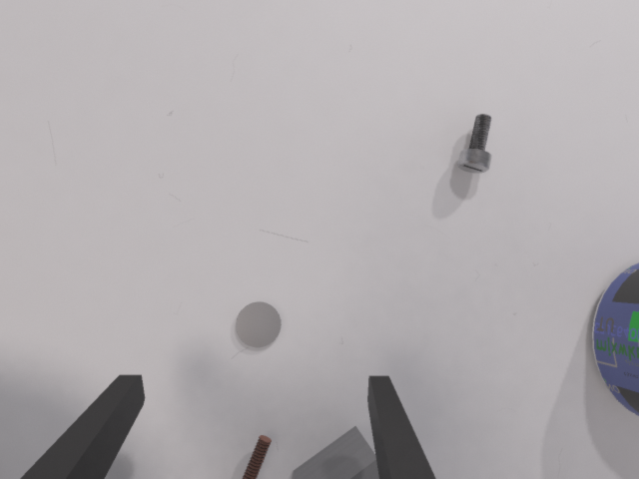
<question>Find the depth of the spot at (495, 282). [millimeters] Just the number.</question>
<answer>212</answer>
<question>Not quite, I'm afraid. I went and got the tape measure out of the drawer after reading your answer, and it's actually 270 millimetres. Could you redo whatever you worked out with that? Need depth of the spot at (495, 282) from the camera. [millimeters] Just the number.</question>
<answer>270</answer>
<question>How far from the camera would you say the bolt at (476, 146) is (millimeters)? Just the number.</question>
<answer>261</answer>
